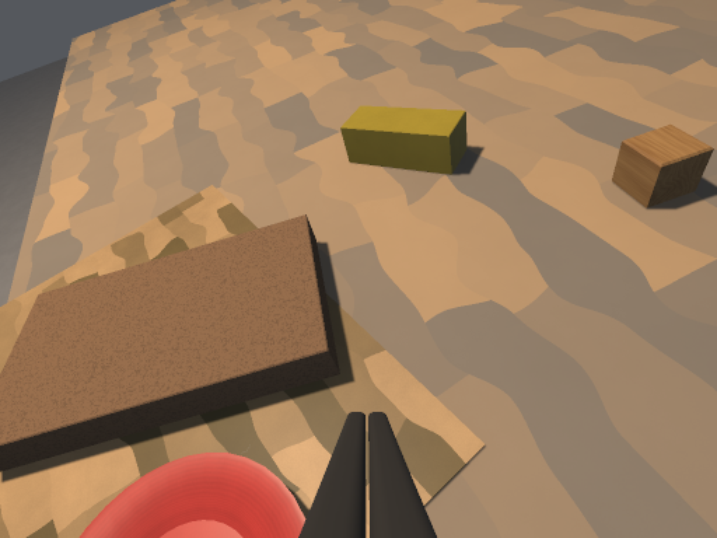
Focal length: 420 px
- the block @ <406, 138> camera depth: 37.9 cm
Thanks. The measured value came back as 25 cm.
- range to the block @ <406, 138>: 25 cm
